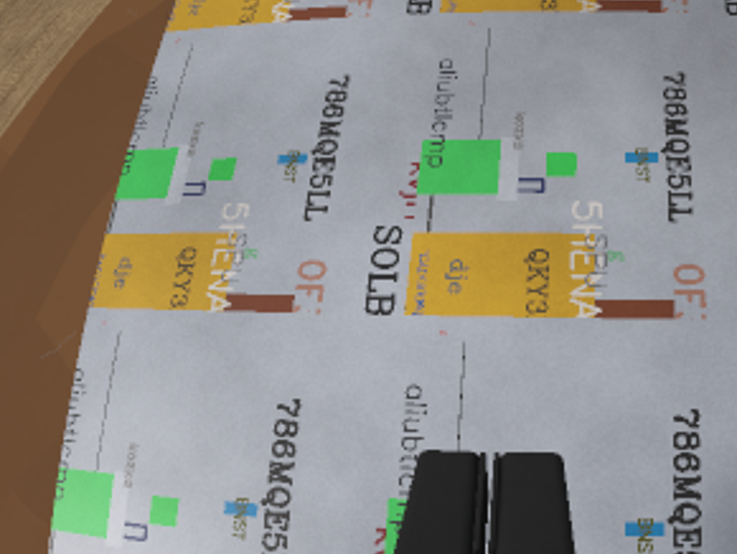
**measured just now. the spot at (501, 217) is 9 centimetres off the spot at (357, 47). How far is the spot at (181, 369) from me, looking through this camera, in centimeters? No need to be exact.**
26 centimetres

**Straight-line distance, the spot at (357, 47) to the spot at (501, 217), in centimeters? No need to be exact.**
9 centimetres

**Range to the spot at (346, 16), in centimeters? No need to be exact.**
31 centimetres

